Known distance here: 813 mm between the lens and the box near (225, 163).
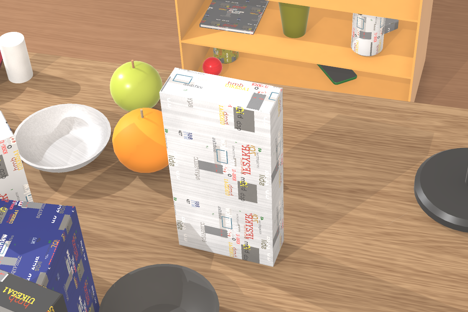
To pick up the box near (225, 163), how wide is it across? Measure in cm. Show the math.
Depth ≈ 81.3 cm (your figure)
Edges: (169, 167), (283, 166)
Size in the image = √((283 - 169)² + (167 - 166)²) = 114 px
Focal length ≈ 900 px
True size = depth × size in the image / focal length = 81.3 × 114 / 900 = 10.3 cm
